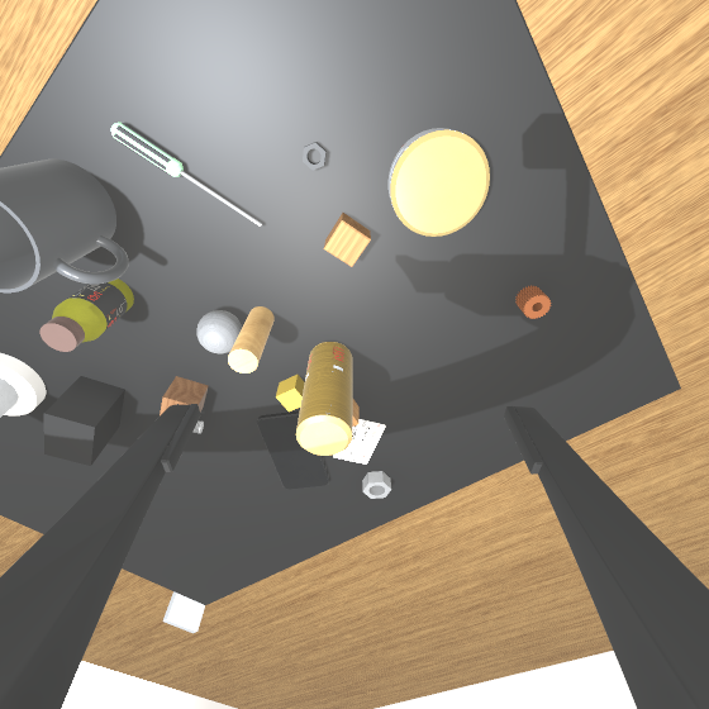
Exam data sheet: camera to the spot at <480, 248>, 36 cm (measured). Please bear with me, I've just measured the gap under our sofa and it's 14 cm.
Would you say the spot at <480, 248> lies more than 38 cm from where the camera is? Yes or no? no
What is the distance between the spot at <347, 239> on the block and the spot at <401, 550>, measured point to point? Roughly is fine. ~238 cm
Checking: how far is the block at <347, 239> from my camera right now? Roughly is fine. ~33 cm
